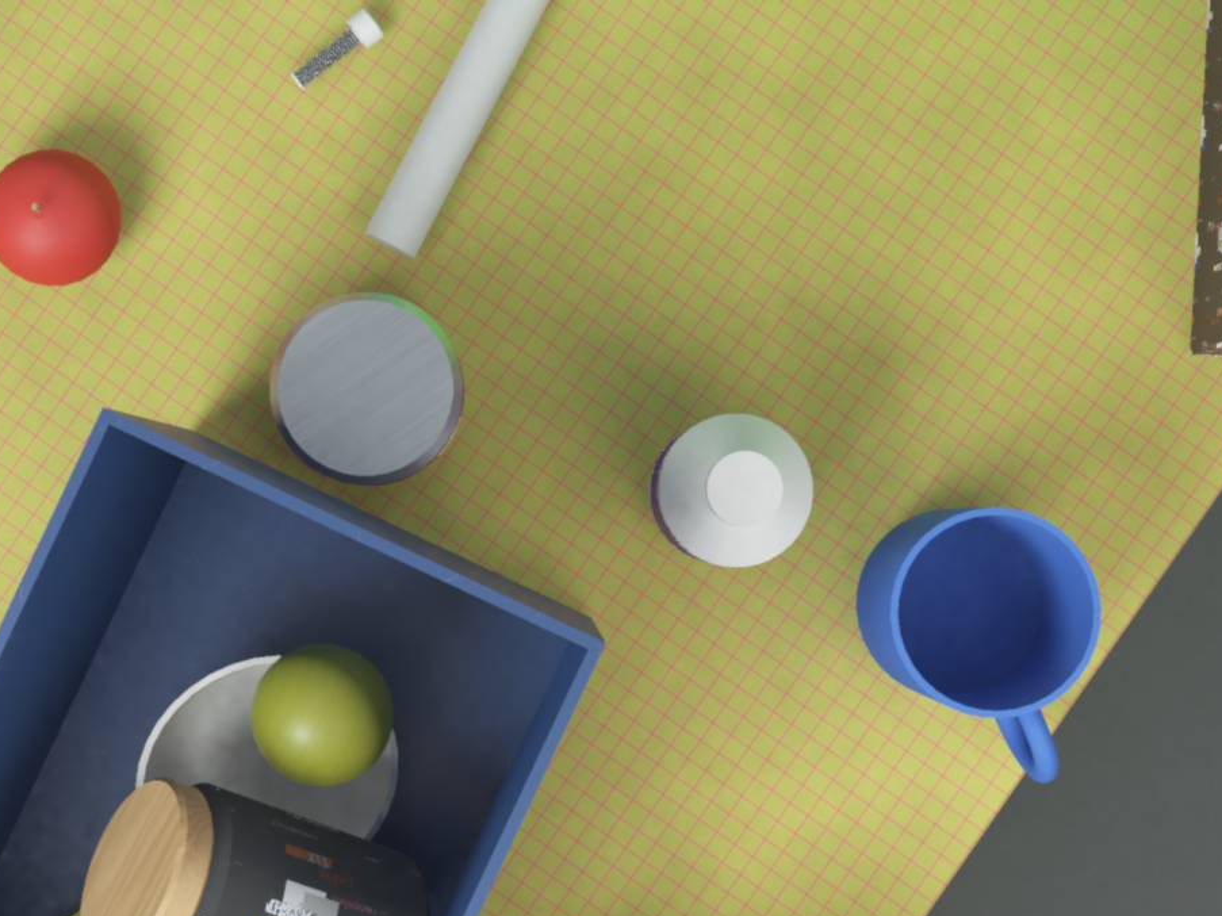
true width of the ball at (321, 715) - 0.057 m.
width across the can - 0.085 m.
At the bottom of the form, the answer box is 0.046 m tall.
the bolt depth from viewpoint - 1.072 m.
